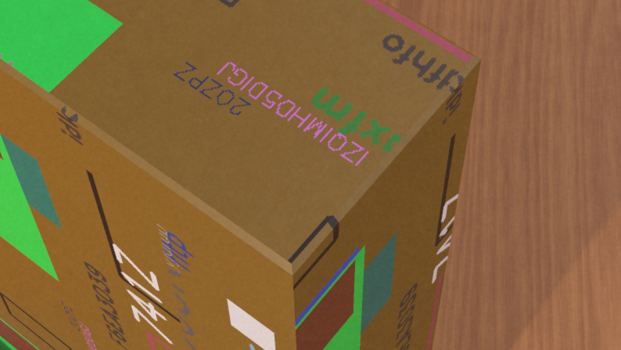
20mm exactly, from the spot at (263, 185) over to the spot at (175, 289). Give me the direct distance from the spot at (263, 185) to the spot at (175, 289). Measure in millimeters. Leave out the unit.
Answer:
20
